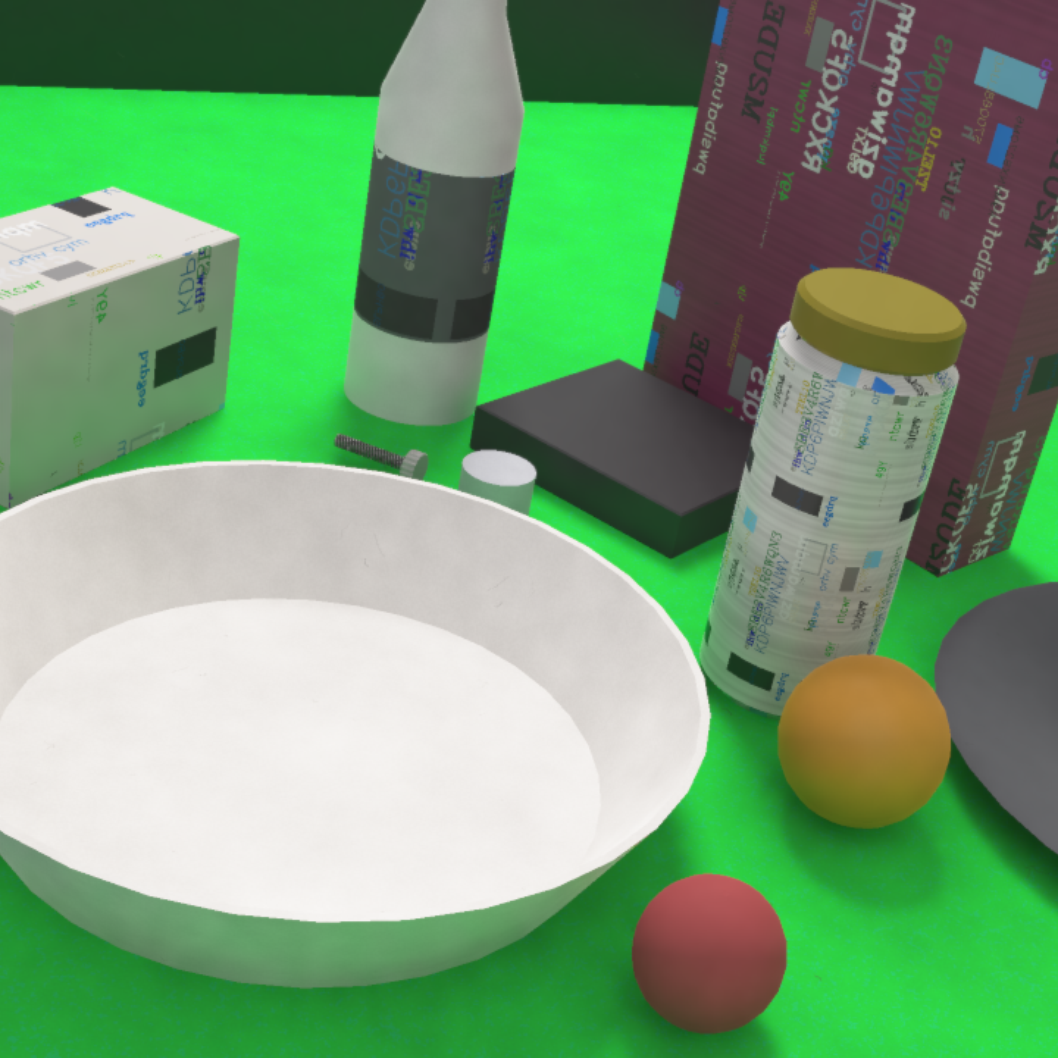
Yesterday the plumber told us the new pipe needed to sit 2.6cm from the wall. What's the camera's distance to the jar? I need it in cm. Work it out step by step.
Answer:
Physical size: about 6.0 cm
Edges: (744, 475), (916, 518)
Size in pixels = sqrt((916 - 744)^2 + (518 - 475)^2) = 177 px
Focal length: about 1780 px
Distance = focal length * physical size / size in pixels = 1780 * 6.0 / 177 = 60.3 cm
